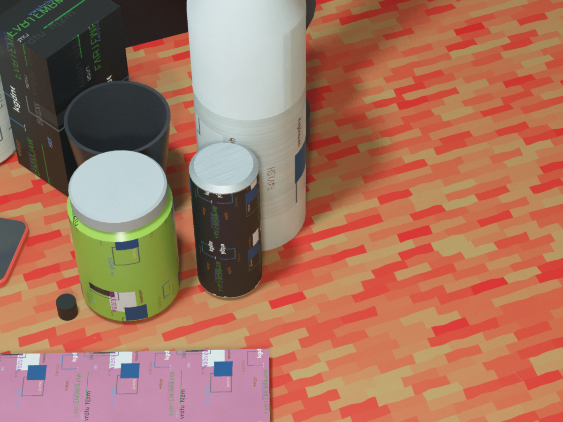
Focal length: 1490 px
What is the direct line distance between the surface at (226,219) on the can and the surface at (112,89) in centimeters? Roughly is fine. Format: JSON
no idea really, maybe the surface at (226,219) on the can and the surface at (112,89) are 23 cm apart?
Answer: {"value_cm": 17}
